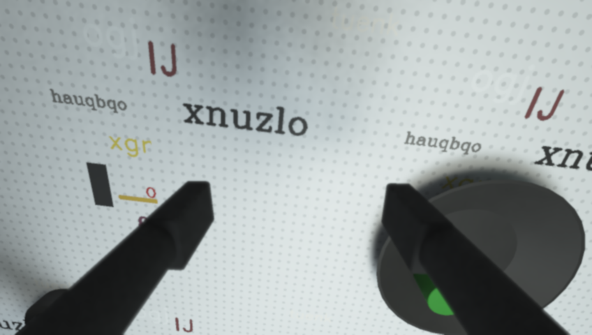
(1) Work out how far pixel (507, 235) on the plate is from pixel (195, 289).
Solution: 12.5 inches
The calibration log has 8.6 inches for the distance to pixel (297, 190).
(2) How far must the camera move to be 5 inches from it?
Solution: 3.6 inches
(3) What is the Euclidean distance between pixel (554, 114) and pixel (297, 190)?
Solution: 8.2 inches
